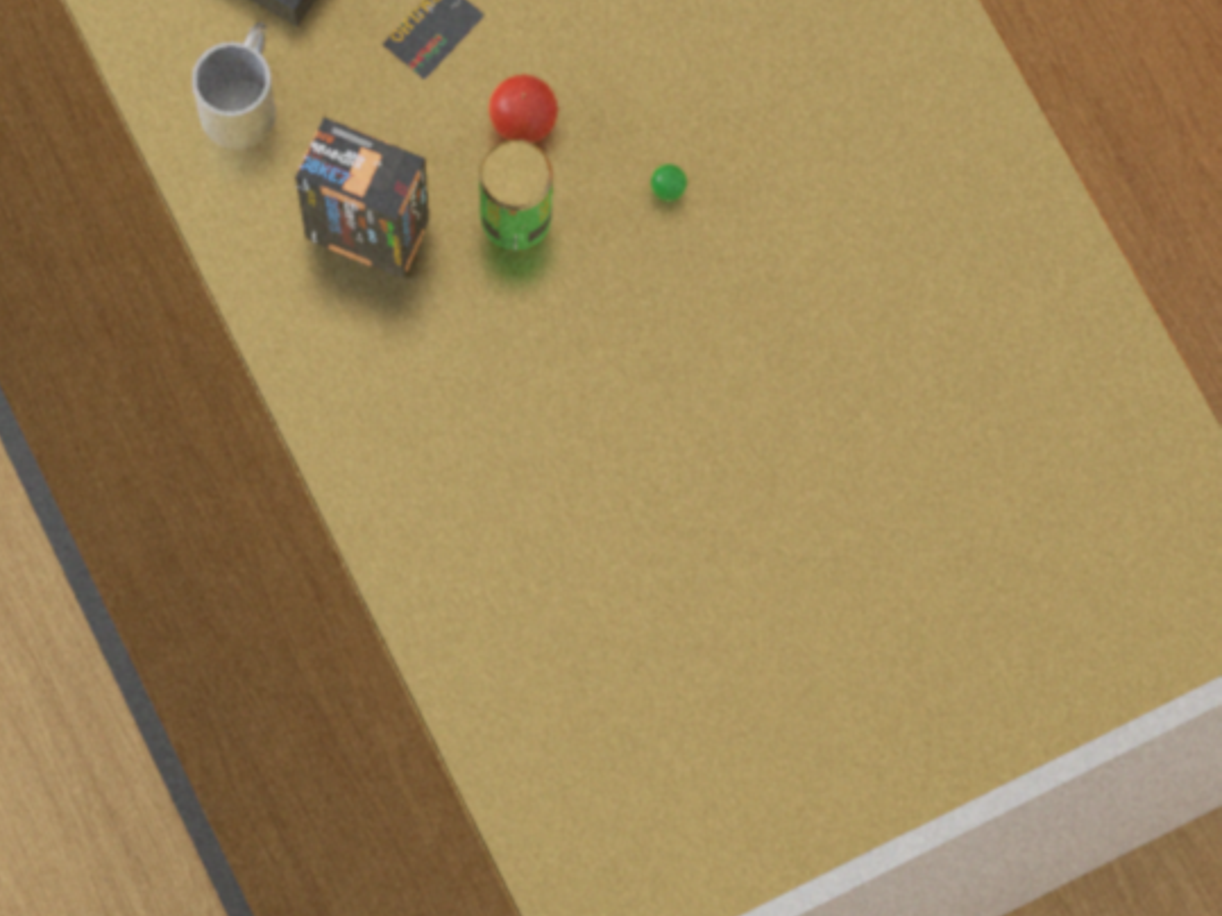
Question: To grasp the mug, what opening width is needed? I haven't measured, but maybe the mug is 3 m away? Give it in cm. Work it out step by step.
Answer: Distance ≈ 367.2 cm
Edges: (196, 92), (270, 83)
Size in the image = √((270 − 196)² + (92 − 83)²) = 75 px
Focal length ≈ 3990 px
True size = distance × size in the image ÷ focal length = 367.2 × 75 ÷ 3990 = 6.9 cm
